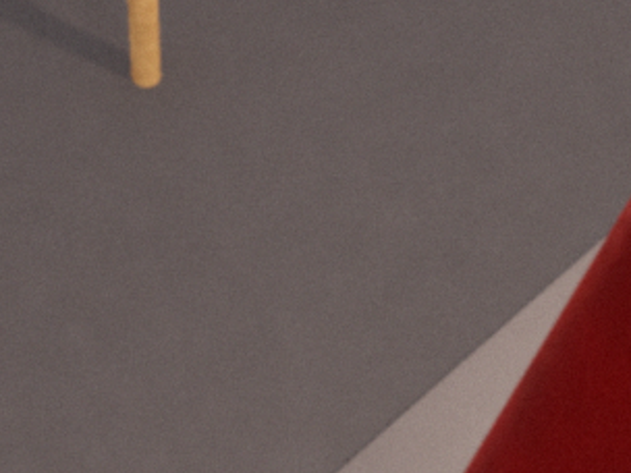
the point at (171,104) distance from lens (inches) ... 88
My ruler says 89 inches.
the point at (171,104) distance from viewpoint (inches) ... 89
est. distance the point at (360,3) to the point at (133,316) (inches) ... 18
